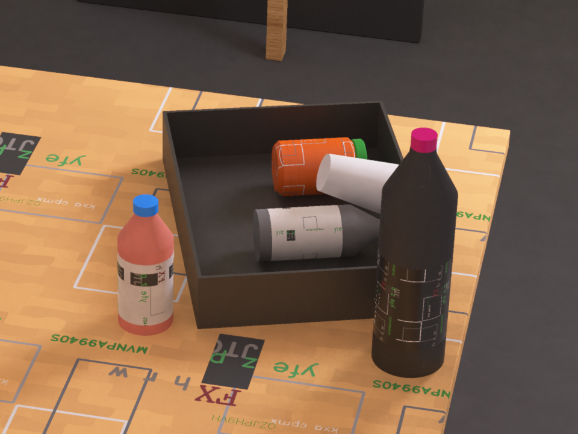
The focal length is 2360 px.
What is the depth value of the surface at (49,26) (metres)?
4.9 metres

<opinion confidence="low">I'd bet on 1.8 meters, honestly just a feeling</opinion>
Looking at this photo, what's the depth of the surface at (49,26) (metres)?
4.9 metres

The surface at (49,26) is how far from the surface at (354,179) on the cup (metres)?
2.04 metres

